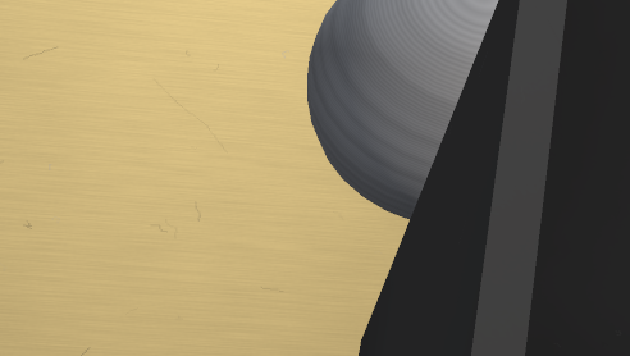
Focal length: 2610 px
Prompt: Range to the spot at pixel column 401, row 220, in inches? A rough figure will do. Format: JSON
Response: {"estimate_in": 21}

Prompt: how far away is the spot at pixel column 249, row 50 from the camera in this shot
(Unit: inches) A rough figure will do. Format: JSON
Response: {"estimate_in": 22}

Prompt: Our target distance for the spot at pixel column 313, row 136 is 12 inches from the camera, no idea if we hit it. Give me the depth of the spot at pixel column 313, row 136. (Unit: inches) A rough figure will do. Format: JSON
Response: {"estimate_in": 22}

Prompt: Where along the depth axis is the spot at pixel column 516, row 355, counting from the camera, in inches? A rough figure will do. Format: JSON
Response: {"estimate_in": 15}

